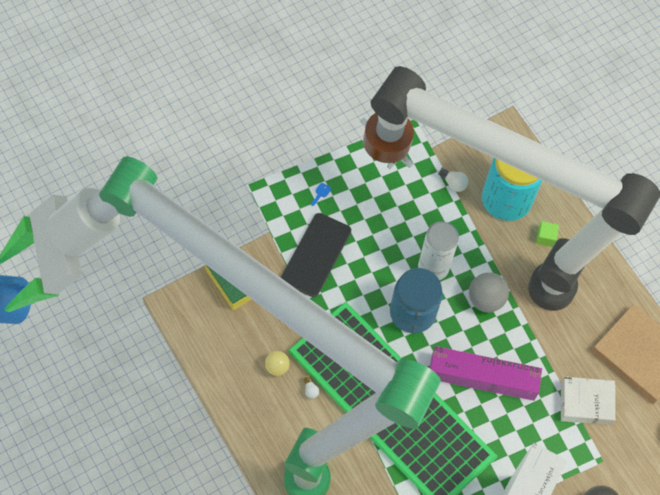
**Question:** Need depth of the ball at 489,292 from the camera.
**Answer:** Close to 229 cm.

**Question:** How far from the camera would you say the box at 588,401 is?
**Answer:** Approximately 225 cm.

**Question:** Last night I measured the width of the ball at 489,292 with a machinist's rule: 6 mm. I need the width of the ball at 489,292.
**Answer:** It looks closer to 6 cm, so I'd double-check that 6 mm.

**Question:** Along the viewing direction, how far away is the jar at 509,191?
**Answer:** About 230 cm.

